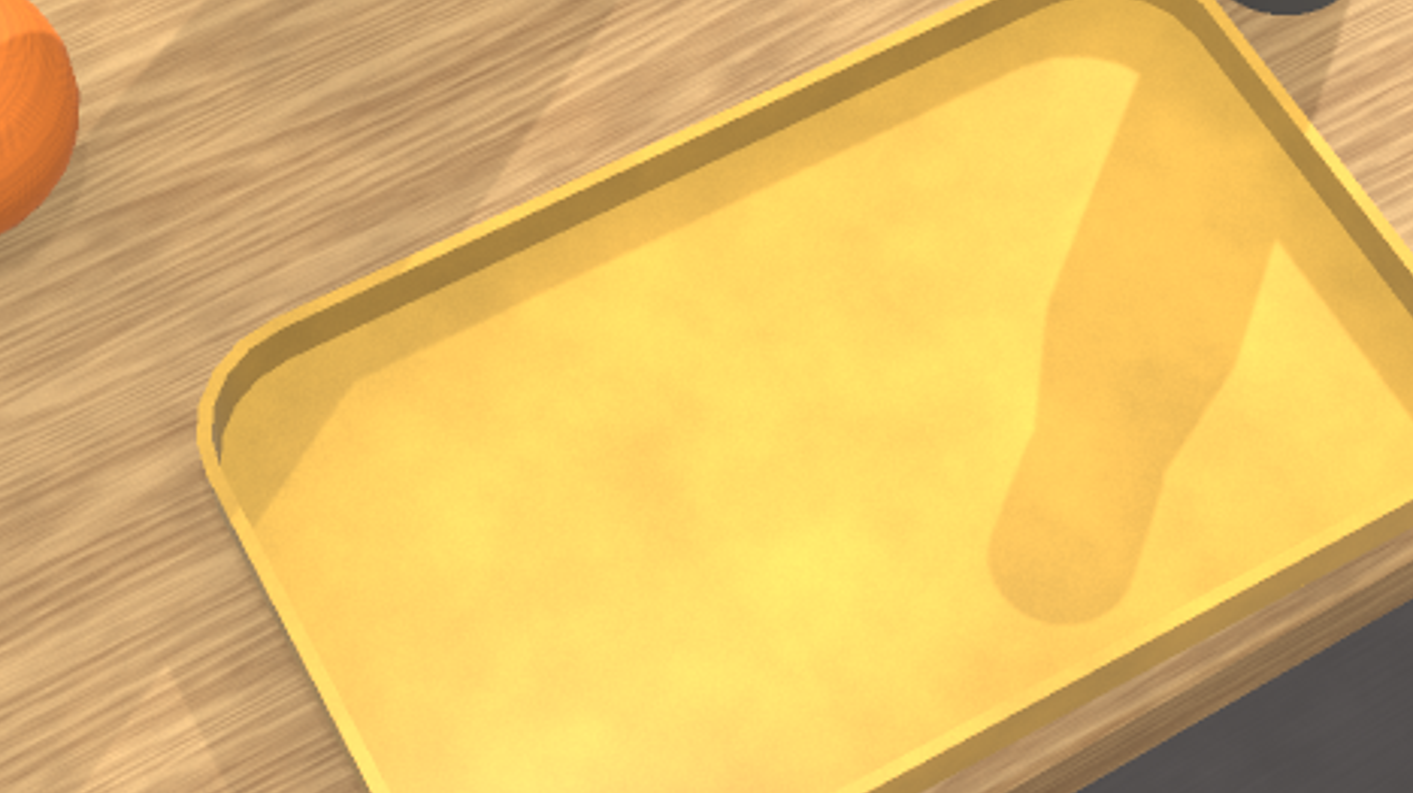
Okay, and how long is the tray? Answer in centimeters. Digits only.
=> 28.3
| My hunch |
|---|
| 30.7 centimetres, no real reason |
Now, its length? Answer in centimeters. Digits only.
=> 28.3
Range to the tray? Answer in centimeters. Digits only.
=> 78.2
